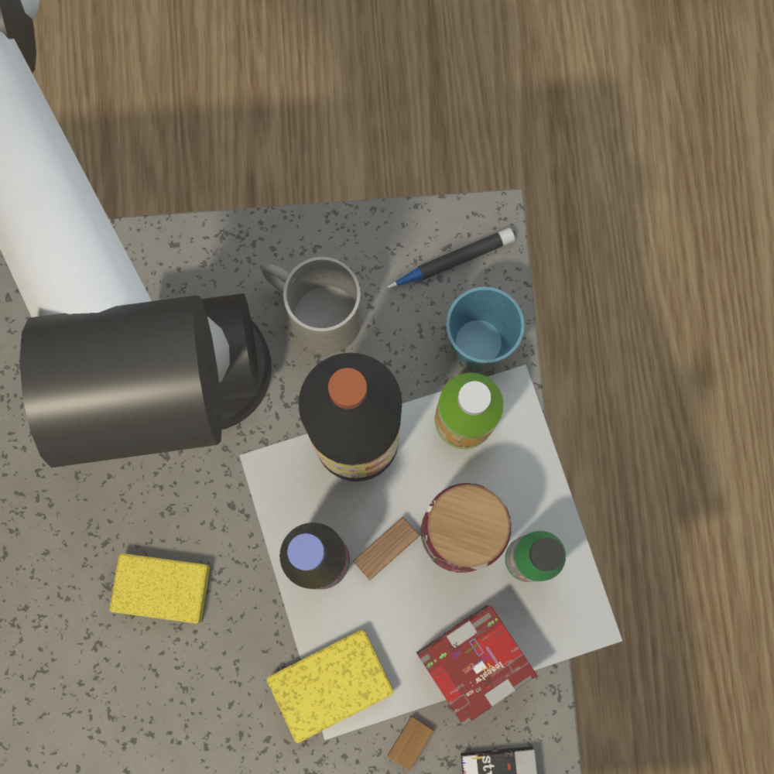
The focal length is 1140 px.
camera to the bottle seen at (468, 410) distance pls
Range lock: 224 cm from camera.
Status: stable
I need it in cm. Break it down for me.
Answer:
Depth = 224.0 cm, as given
No estimate is needed, so the answer is 224.0 cm.
